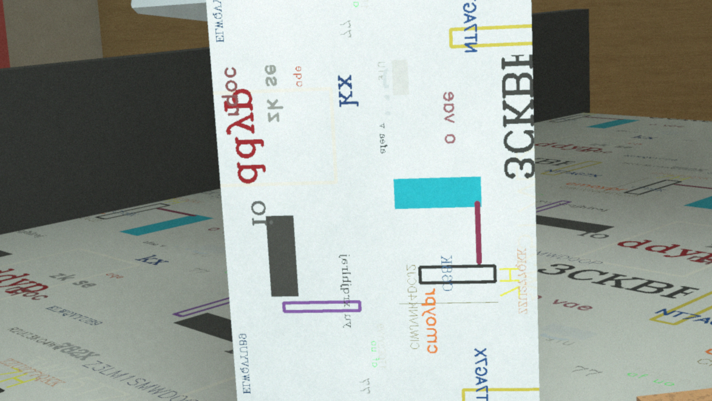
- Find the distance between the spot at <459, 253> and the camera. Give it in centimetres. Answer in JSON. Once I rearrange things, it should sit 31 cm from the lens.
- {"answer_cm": 26.3}
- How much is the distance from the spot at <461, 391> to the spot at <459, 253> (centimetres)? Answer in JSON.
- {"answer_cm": 3.4}
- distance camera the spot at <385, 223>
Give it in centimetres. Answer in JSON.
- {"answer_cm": 26.4}
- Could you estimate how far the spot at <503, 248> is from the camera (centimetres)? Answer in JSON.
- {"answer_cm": 26.2}
